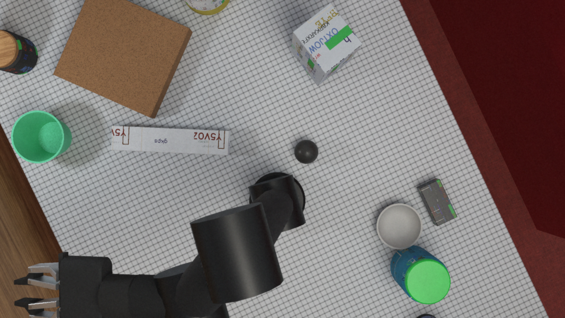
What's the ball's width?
Measured across, the ball comes to 4 cm.

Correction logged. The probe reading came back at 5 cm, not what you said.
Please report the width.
In reality, the ball is 5 cm wide.

